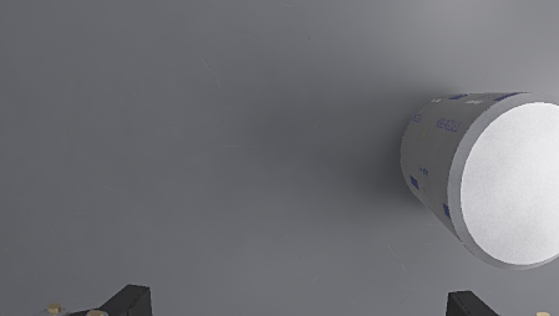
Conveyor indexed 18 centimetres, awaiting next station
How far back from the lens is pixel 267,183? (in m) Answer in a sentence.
Pixel 267,183 is at a depth of 0.277 m.
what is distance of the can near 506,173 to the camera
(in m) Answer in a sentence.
The camera depth at the can near 506,173 is 0.157 m.
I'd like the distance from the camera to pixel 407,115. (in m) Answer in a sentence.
The camera sees pixel 407,115 at a depth of 0.264 m.
